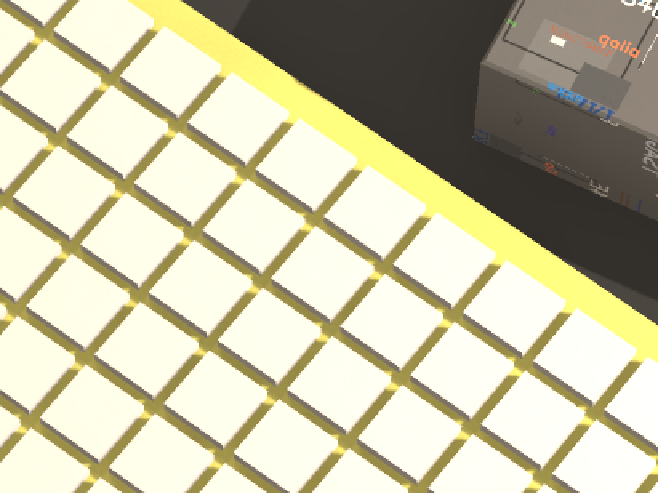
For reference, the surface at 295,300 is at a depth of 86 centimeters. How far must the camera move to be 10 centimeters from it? It works out to 76 centimeters.
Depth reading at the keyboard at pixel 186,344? The depth is 85.4 centimeters.
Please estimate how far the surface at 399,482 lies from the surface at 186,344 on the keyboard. It comes to 4.4 centimeters.
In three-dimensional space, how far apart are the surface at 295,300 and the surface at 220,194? It comes to 2.4 centimeters.
